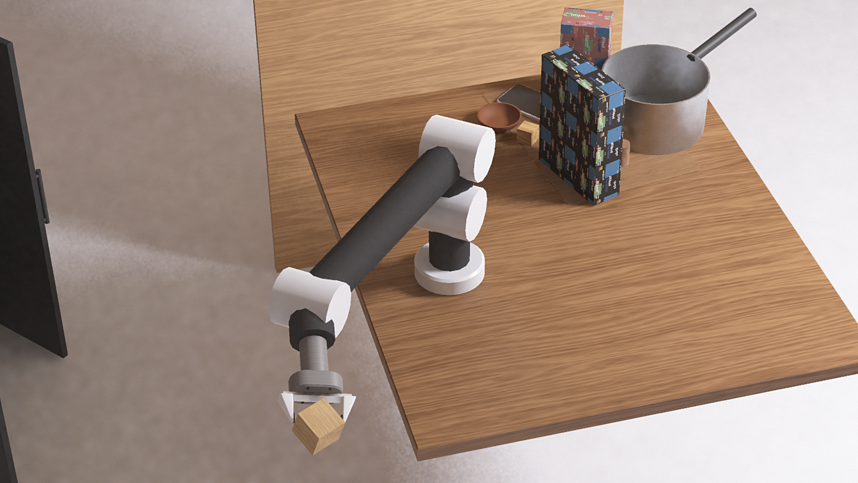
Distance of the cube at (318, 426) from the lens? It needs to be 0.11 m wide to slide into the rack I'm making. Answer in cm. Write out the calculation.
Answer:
True size ≈ 6.9 cm
Opposite edges: (300, 441), (335, 412)
Size in the image = √((335 − 300)² + (441 − 412)²) = 45 px
Focal length ≈ 1910 px
Distance from the camera = focal length × true size / size in the image = 1910 × 6.9 / 45 = 292.9 cm
